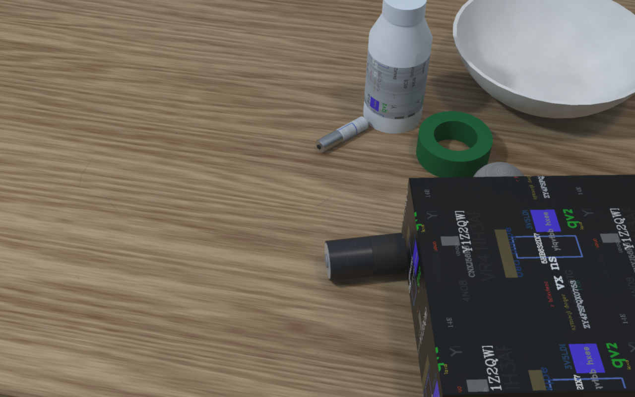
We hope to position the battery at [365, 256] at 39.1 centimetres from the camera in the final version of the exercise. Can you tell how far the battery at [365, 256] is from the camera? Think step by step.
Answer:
Actual size ≈ 5.2 cm
Opposite edges: (325, 261), (407, 252)
Apparent size = sqrt((407 - 325)^2 + (261 - 252)^2) = 82 px
Focal length ≈ 810 px
Distance = focal length * actual size / apparent size = 810 * 5.2 / 82 = 51.4 cm
